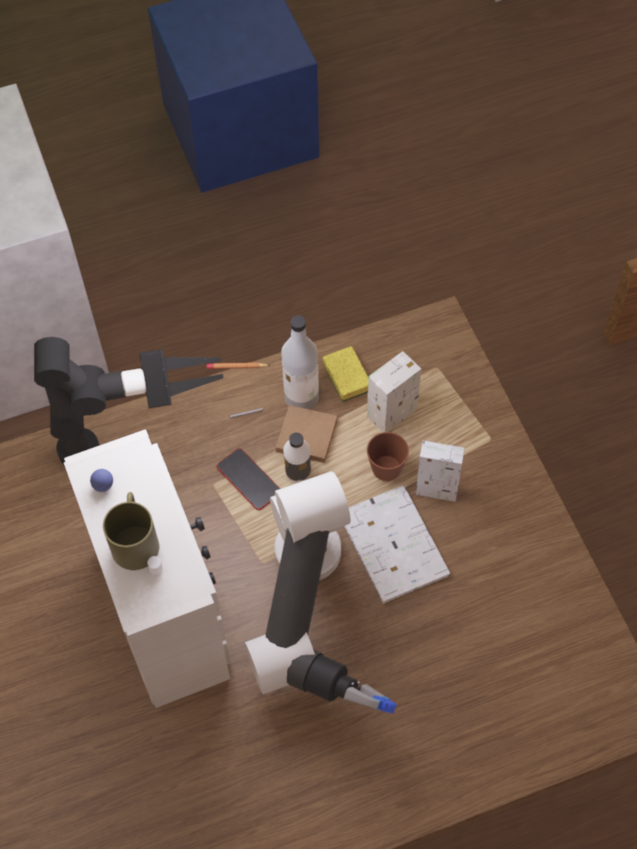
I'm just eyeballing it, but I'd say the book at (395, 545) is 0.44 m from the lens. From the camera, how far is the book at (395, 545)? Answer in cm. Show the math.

Actual size ≈ 22.1 cm
Opposite edges: (372, 498), (416, 588)
Apparent size = √((416 − 372)² + (588 − 498)²) = 100 px
Focal length ≈ 1340 px
Depth = focal length × actual size ÷ apparent size = 1340 × 22.1 ÷ 100 = 296.1 cm
